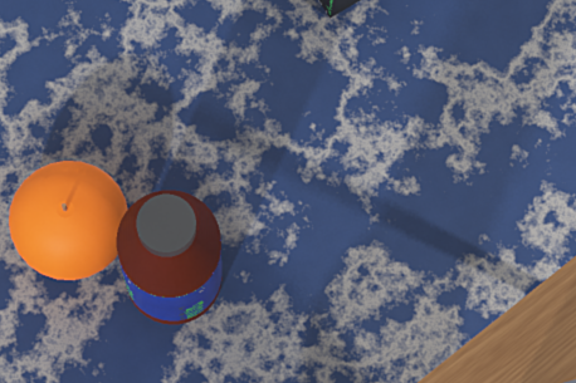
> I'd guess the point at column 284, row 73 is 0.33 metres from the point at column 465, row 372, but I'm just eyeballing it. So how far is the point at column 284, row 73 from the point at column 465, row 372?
0.36 metres
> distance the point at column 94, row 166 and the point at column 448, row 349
0.226 metres
